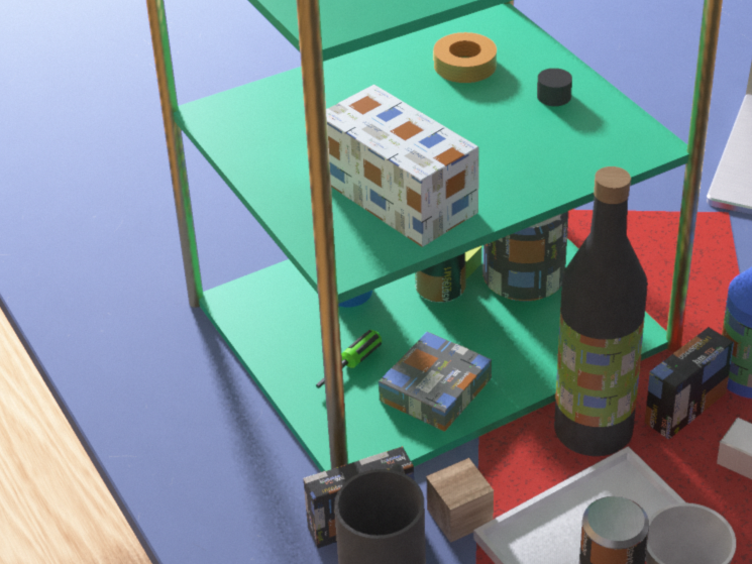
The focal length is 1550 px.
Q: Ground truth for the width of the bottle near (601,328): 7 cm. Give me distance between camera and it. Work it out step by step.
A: Actual span ≈ 7.0 cm (as stated)
Edge pixels: (560, 307), (644, 315)
Span in pixels = √((644 − 560)² + (315 − 307)²) = 84 px
Distance = focal length × actual span / span in pixels = 1550 × 7.0 / 84 = 129.2 cm
